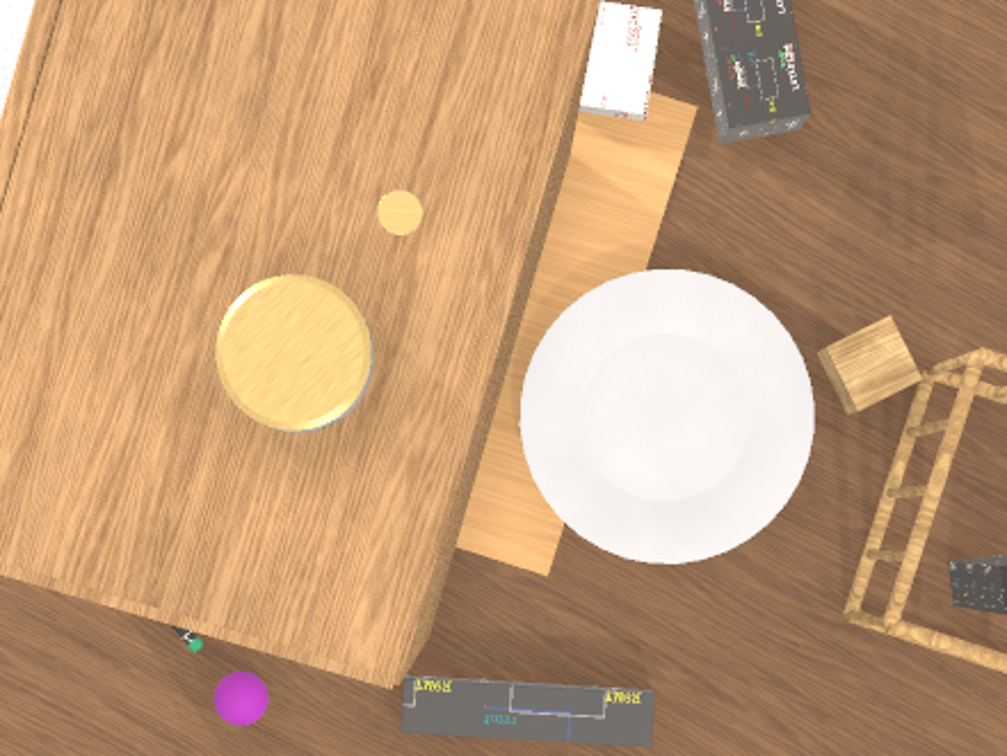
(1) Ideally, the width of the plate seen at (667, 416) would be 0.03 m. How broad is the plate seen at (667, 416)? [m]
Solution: 0.23
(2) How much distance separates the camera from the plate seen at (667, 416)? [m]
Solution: 1.85
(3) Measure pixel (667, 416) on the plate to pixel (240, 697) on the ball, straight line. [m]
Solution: 0.4
